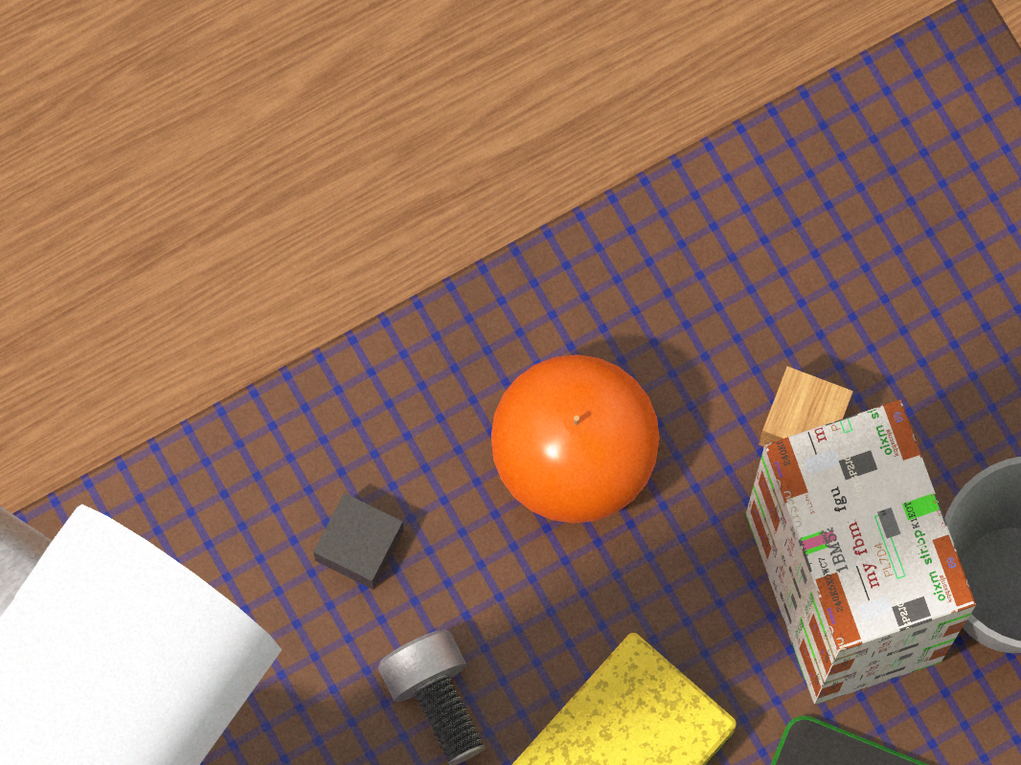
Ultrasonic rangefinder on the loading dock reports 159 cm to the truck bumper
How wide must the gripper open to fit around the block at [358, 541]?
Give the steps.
Depth ≈ 205.2 cm
Opposite edges: (327, 525), (390, 557)
Span in the image = √((390 - 327)² + (557 - 525)²) = 71 px
Focal length ≈ 4360 px
True span = depth · span in the image / focal length = 205.2 · 71 / 4360 = 3.3 cm
